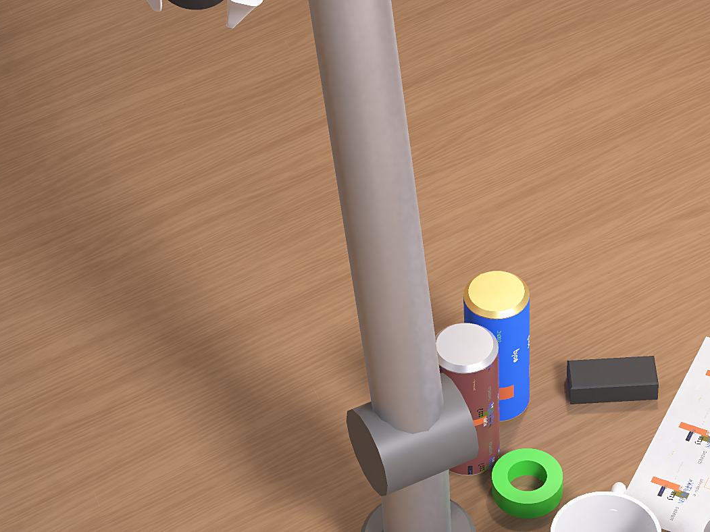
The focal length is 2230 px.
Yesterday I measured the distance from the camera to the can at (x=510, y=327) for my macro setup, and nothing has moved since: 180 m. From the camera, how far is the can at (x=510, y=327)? Roughly 178 cm. The 180 m figure must have the wrong number or unit.
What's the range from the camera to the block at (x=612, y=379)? 186 cm, roughly.
